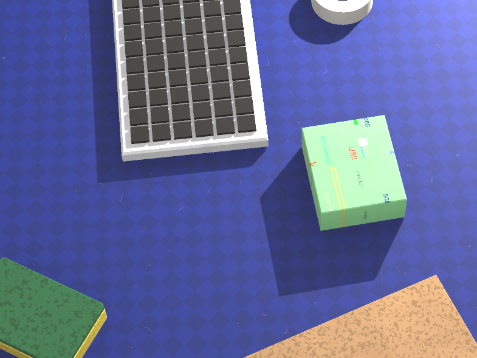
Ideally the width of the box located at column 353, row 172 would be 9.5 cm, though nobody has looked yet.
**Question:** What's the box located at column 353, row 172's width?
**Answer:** 7.7 cm

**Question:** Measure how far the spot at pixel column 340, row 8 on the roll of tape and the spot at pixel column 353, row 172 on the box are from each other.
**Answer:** 18.9 cm

